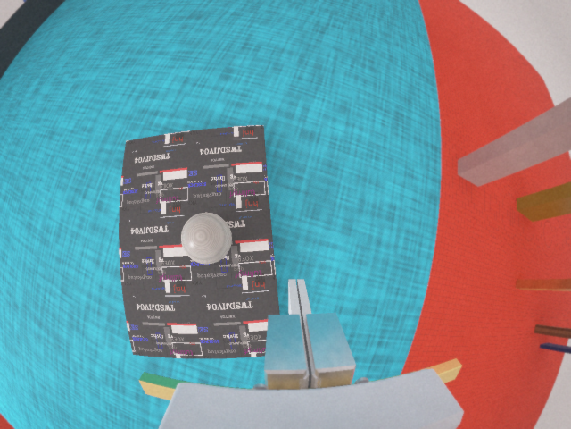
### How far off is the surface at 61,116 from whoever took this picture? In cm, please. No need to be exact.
22 cm

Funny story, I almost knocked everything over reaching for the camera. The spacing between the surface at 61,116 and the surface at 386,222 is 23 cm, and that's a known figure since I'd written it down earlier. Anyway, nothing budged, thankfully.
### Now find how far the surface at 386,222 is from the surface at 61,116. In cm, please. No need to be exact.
23 cm

